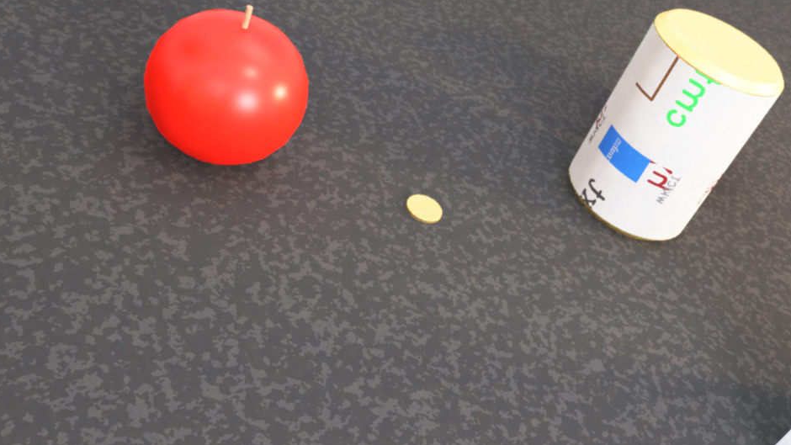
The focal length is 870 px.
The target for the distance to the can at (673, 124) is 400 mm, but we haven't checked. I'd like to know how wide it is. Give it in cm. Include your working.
Depth ≈ 45.7 cm
Endpoints: (614, 89), (728, 165)
Size in the image = √((728 - 614)² + (165 - 89)²) = 137 px
Actual size = depth · size in the image / focal length = 45.7 · 137 / 870 = 7.2 cm
